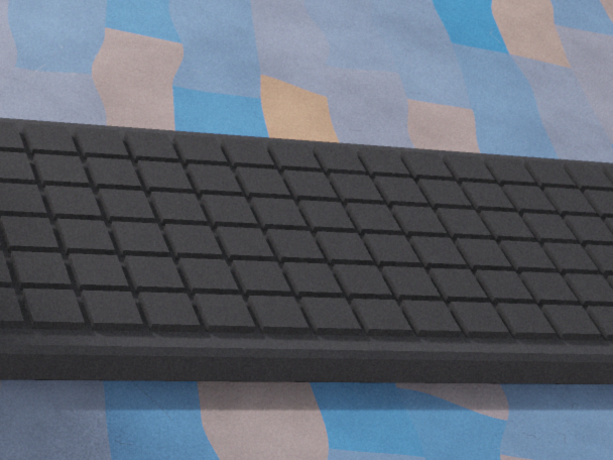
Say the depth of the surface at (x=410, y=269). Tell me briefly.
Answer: About 59.4 cm from the camera.
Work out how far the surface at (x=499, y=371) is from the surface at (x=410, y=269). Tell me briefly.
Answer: 4.9 cm
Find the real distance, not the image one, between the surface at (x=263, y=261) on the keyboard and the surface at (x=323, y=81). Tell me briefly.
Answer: It comes to 17.6 cm.
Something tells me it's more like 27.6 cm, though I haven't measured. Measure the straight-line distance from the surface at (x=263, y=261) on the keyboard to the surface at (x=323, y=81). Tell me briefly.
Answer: I get 17.6 cm.
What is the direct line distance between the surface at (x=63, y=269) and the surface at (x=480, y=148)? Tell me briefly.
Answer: Around 24.5 cm.
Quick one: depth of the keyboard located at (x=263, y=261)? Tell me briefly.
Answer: Approximately 57.1 cm.
